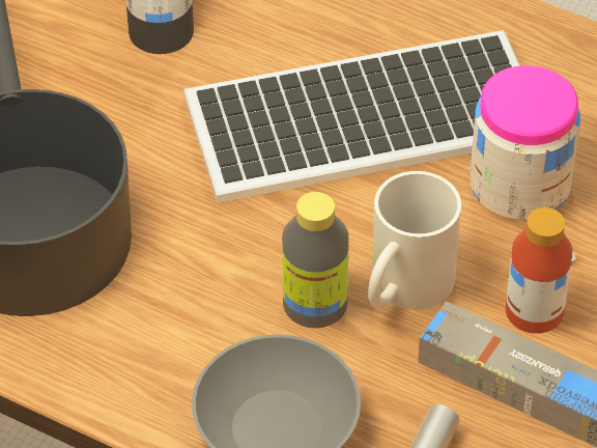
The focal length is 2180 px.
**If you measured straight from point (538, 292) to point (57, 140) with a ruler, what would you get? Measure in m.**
0.44

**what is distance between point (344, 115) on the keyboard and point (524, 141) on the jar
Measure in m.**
0.2

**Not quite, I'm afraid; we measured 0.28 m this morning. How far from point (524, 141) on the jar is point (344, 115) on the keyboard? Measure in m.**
0.28

